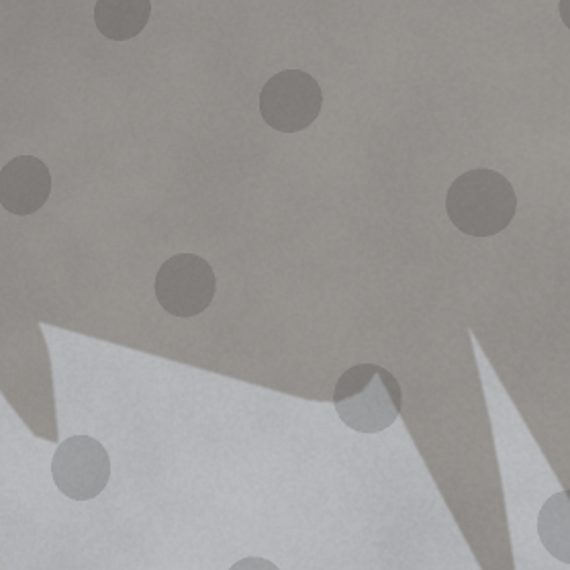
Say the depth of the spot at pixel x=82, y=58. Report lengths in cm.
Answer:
around 18.3 cm
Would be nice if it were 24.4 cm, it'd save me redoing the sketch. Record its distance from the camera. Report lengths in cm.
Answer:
around 18.3 cm
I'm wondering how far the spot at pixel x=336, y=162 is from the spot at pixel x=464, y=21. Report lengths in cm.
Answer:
around 3.3 cm
